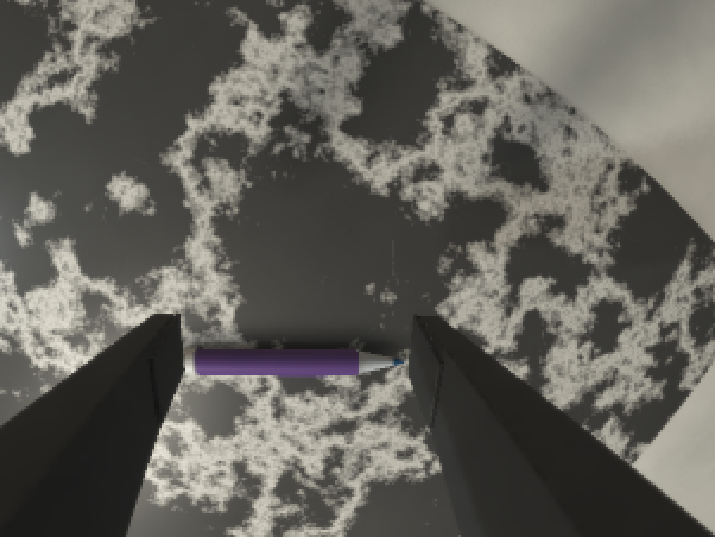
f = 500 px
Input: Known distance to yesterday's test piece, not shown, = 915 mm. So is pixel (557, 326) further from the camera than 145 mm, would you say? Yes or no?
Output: yes
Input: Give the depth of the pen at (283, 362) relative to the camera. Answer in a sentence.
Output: The distance from the camera to the pen at (283, 362) is 177 mm.
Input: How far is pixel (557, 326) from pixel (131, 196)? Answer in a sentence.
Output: The 3D distance between pixel (557, 326) and pixel (131, 196) comes to 170 mm.
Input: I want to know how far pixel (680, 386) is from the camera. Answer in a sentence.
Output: The camera depth at pixel (680, 386) is 210 mm.
